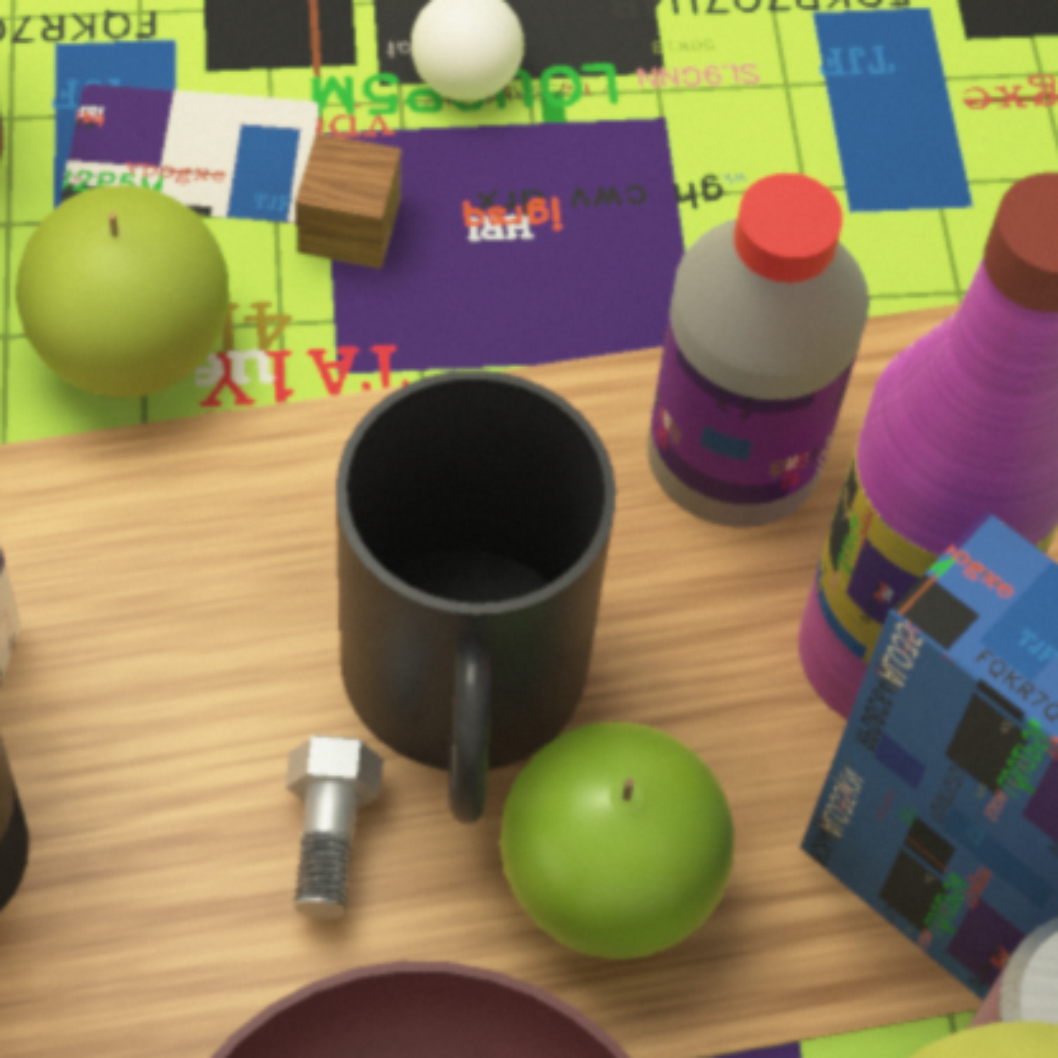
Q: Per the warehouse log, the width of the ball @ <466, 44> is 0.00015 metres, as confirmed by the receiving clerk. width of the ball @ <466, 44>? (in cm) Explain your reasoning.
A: 0.00015 metres can't be right, so I'll go by the picture.
Depth ≈ 90.2 cm
Endpoints: (429, 83), (506, 5)
Span in the image = √((506 − 429)² + (83 − 5)²) = 110 px
Focal length ≈ 2570 px
Actual span = depth × span in the image ÷ focal length = 90.2 × 110 ÷ 2570 = 3.9 cm
